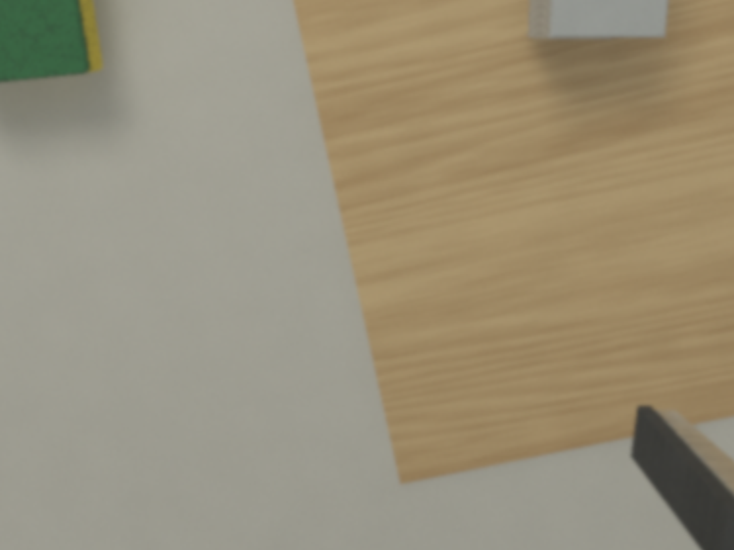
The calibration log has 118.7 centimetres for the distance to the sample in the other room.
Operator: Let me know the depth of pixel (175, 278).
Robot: Around 35.4 centimetres.
